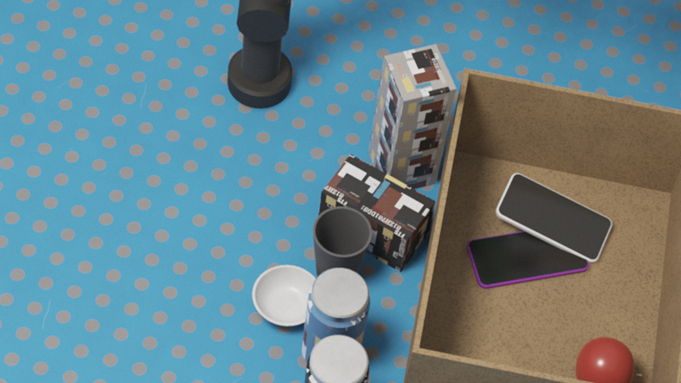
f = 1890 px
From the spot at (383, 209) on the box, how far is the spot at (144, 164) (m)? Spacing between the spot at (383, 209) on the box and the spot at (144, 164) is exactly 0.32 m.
0.32 m
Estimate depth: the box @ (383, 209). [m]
2.29 m
